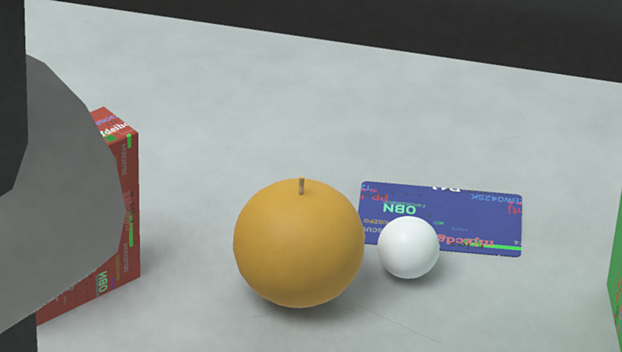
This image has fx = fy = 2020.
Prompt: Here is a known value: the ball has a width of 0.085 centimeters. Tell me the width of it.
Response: About 3.1 centimeters, going by the photo. Is 0.085 centimeters a typo?

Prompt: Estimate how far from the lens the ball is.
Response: approximately 100 centimeters

